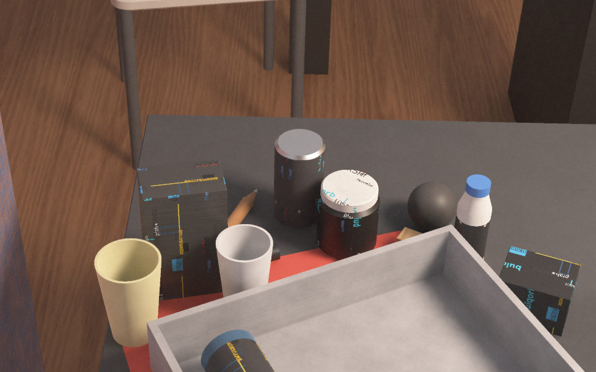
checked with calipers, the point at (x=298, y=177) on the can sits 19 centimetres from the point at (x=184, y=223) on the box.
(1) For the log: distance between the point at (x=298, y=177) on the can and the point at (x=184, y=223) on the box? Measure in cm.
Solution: I get 19 centimetres.
